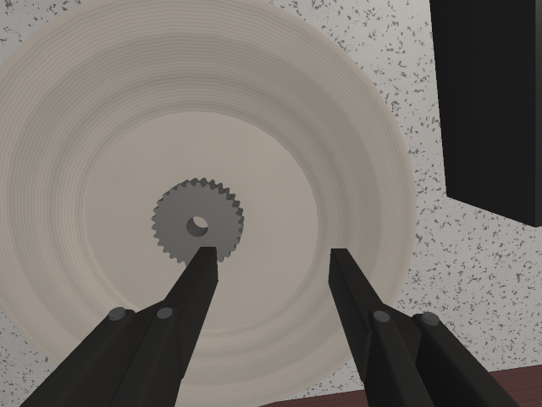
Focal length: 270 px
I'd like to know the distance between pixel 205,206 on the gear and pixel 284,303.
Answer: The segment joining pixel 205,206 on the gear and pixel 284,303 has a length of 8.8 centimetres.
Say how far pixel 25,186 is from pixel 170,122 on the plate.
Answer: Taking depth into account, pixel 170,122 on the plate and pixel 25,186 are 8.8 centimetres apart.
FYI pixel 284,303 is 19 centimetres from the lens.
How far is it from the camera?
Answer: The distance between the lens and pixel 284,303 is 19 centimetres.
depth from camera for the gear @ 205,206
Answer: Seen from the camera, the gear @ 205,206 lies at a depth of 15.4 centimetres.
